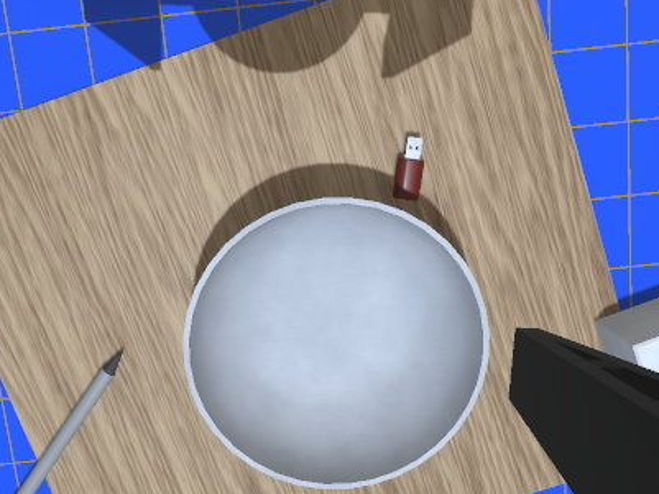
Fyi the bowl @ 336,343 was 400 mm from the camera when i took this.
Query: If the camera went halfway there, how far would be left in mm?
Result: 200 mm
